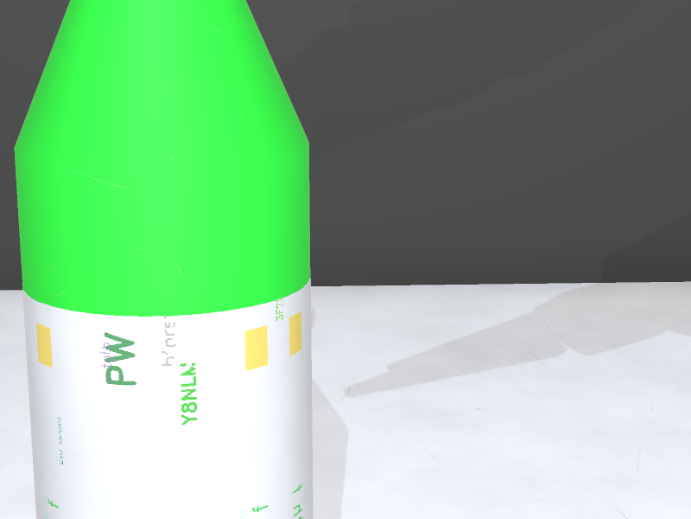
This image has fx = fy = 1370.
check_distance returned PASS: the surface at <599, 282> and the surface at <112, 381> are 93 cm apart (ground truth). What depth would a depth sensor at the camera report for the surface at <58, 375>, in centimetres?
approximately 47.4 cm
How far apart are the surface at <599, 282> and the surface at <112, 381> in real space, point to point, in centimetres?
93 cm
